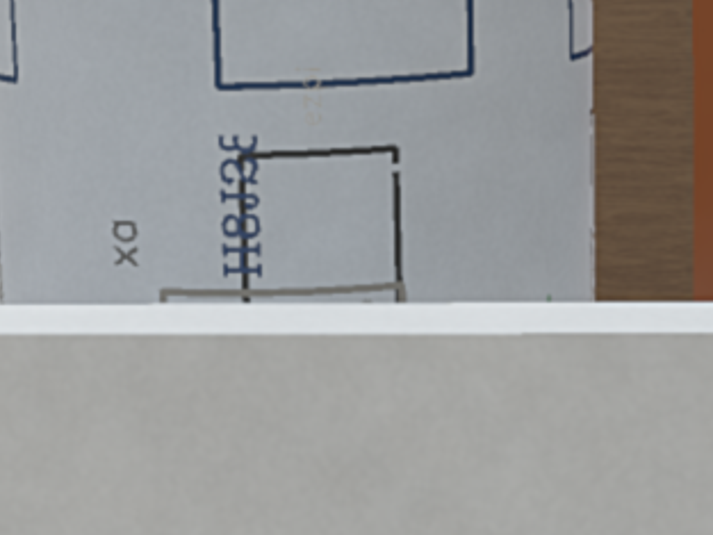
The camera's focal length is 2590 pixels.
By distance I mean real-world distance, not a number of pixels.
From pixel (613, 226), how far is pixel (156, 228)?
112.5 in
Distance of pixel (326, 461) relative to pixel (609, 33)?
114.7 in
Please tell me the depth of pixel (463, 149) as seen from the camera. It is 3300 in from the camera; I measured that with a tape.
I think there's been a mix-up: it looks like 11.3 in, not 3300 in.
